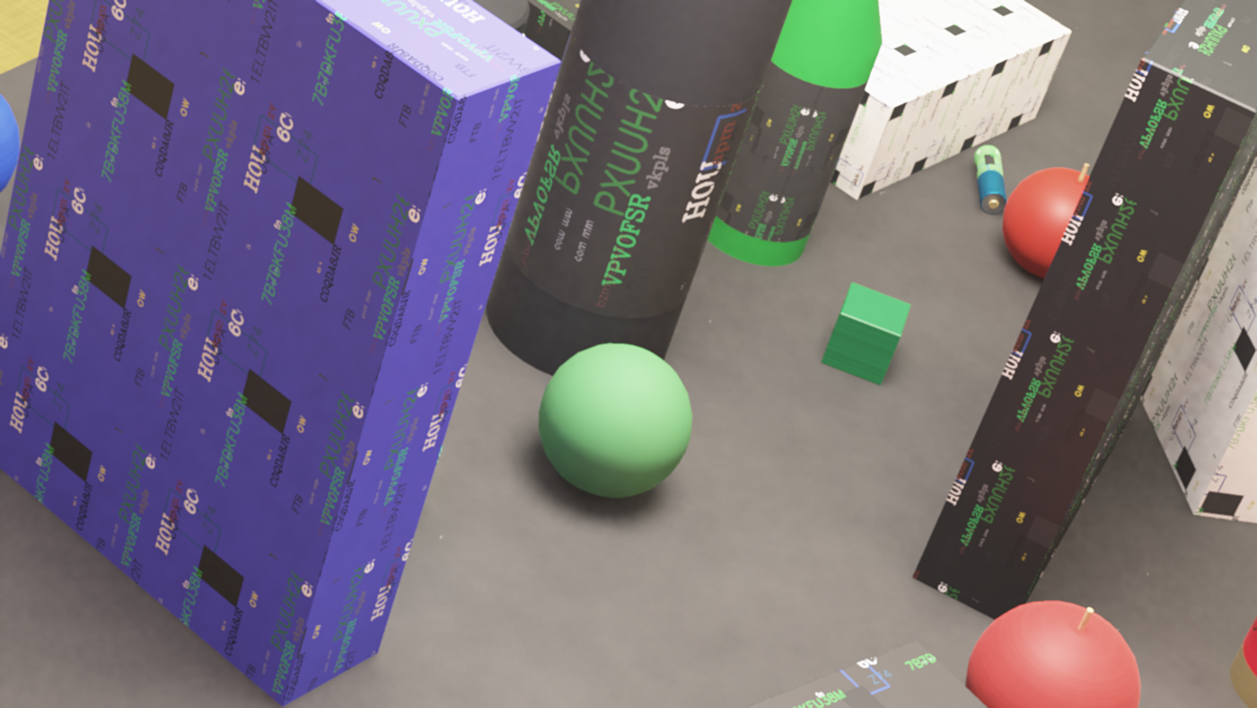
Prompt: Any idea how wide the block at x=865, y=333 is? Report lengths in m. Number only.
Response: 0.03

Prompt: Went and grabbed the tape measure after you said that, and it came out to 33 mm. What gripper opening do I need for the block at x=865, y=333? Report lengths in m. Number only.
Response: 0.033

